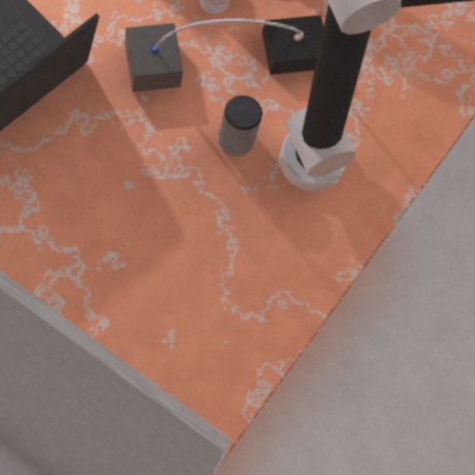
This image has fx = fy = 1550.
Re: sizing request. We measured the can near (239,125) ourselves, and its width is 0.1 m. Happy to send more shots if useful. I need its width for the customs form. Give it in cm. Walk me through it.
True size ≈ 10.0 cm, as given
No estimate is needed, so the answer is 10.0 cm.
